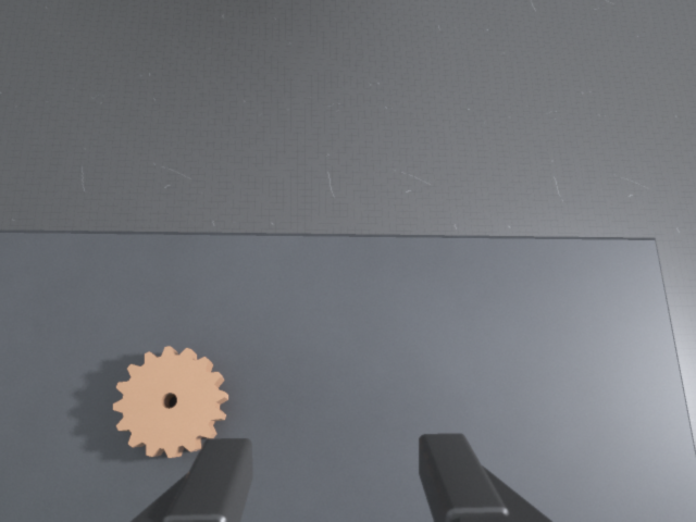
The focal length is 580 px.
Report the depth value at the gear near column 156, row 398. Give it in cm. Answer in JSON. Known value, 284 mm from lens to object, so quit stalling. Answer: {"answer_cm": 28.4}
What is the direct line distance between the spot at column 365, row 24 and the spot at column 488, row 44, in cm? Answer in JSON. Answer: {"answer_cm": 30.1}
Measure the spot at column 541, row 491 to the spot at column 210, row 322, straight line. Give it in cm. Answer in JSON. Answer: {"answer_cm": 19.9}
